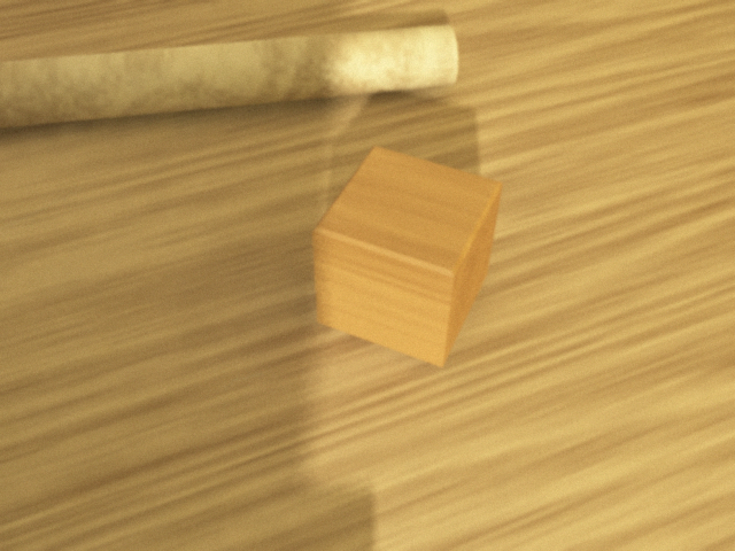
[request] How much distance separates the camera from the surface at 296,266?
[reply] 27.5 centimetres
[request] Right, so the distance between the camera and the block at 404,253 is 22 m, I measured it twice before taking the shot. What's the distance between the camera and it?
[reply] I think there's been a mix-up: it looks like 22.1 centimetres, not 22 m.
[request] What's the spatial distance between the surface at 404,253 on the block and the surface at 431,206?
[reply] 2.1 centimetres
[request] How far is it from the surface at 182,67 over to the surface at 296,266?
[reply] 10 centimetres
